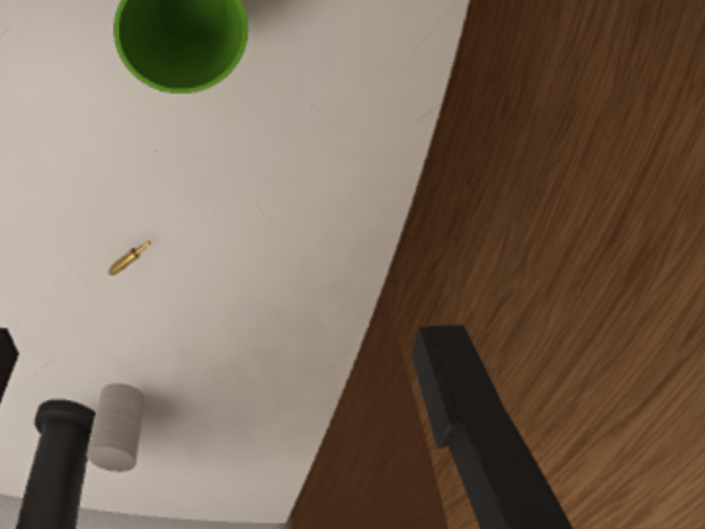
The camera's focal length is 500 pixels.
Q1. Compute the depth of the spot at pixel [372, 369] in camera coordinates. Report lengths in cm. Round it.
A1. Along the camera's viewing axis, the spot at pixel [372, 369] is 199 centimetres out.

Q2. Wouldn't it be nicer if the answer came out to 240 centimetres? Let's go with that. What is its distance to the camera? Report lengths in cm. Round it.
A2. The spot at pixel [372, 369] has a depth from the camera of 199 centimetres.

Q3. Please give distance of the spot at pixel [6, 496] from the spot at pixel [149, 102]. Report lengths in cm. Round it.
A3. The vector from the spot at pixel [6, 496] to the spot at pixel [149, 102] has a length of 76 centimetres.

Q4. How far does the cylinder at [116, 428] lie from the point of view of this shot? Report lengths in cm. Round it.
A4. Seen from the camera, the cylinder at [116, 428] lies at a depth of 45 centimetres.

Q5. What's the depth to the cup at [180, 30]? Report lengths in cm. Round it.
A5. The camera sees the cup at [180, 30] at a depth of 29 centimetres.

